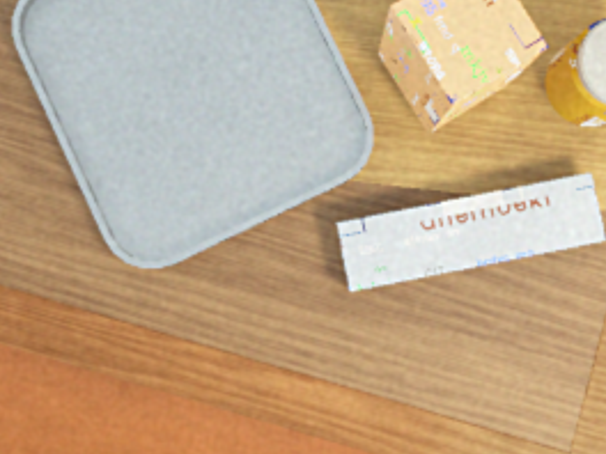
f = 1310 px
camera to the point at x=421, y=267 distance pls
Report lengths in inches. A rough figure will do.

36 inches.

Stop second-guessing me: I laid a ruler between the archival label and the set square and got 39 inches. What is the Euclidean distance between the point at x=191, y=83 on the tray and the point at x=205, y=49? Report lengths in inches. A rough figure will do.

1 inch.

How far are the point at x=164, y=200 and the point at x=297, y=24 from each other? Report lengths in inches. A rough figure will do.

6 inches.

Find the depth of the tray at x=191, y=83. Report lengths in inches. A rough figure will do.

38 inches.

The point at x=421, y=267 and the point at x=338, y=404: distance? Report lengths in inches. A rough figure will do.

32 inches.

